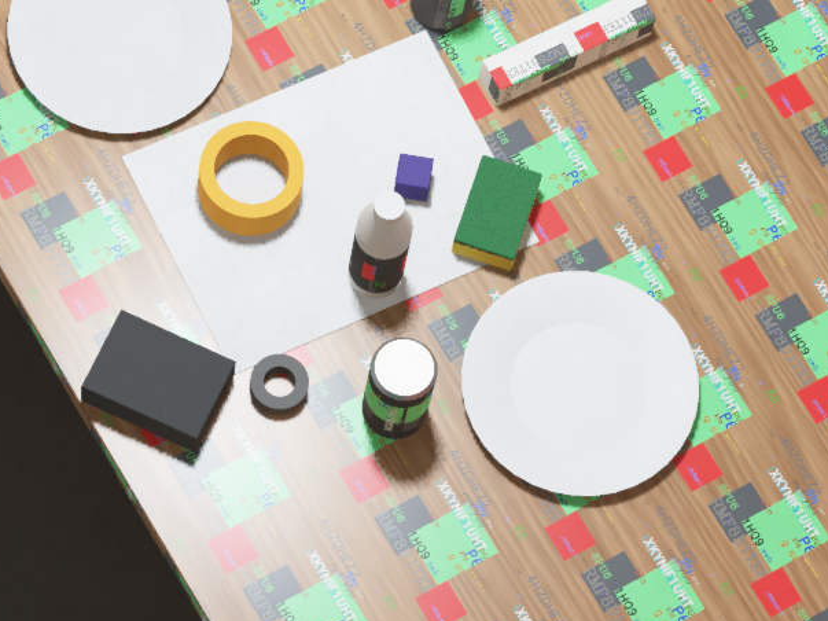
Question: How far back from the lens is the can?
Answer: 382 cm

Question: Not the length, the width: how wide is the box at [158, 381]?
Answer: 13 cm

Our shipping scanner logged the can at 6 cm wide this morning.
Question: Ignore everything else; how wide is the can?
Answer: 6 cm

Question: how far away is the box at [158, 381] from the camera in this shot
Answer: 370 cm

